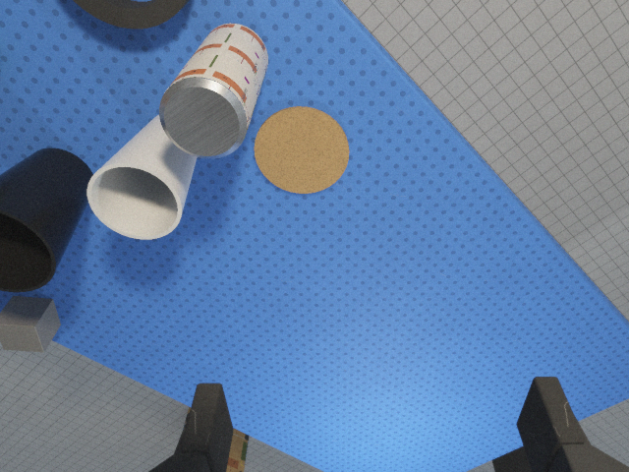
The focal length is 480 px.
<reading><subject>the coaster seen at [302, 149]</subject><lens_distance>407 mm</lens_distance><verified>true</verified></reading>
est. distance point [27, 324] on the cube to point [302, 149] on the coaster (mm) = 327
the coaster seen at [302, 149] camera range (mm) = 407
